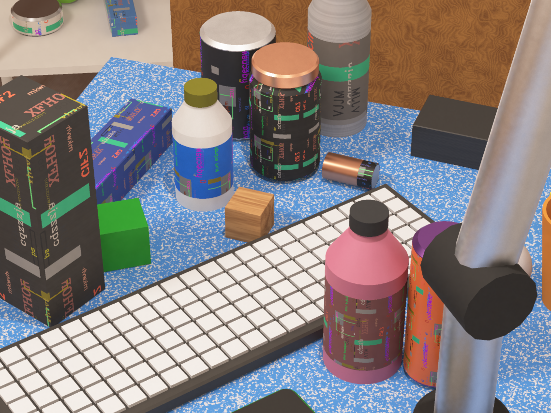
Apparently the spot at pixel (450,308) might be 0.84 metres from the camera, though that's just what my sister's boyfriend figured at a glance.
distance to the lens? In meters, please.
0.96 metres
